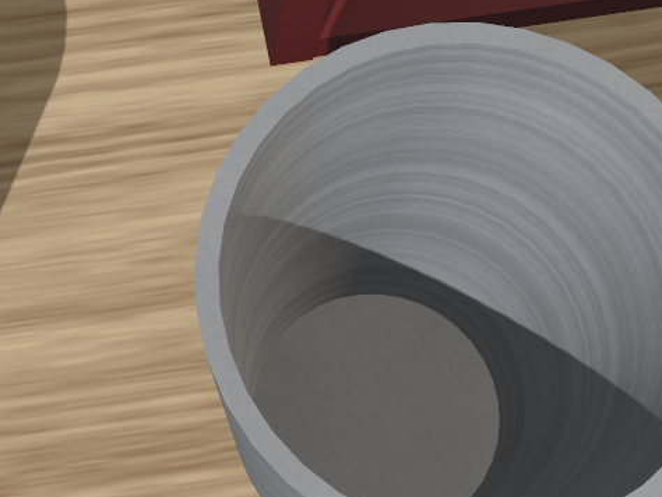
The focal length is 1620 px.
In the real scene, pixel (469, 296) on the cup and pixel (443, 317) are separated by 1.2 cm, point to point.
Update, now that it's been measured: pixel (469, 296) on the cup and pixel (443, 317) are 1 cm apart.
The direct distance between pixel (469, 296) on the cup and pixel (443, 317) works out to 1 cm.
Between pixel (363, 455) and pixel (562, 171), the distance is 5.7 cm.
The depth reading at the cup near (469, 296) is 22.4 cm.
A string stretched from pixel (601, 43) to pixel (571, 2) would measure 1 cm.
